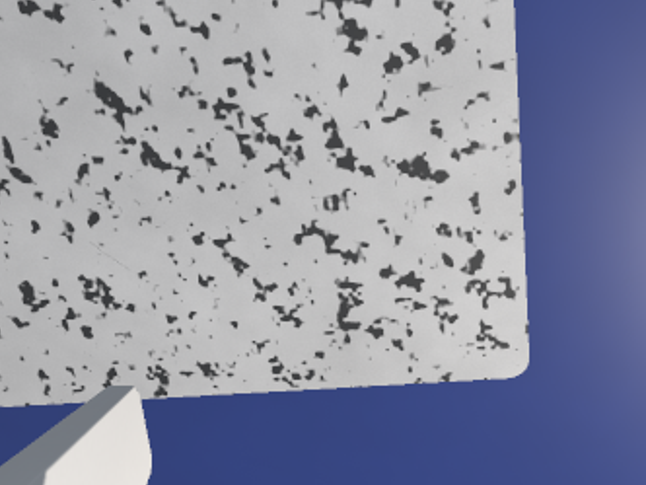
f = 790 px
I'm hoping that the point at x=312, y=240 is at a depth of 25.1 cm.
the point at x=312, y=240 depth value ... 34.8 cm.
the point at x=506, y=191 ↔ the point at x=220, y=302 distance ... 13.9 cm.
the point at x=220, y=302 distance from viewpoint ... 36.8 cm.
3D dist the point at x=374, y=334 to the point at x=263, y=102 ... 11.3 cm.
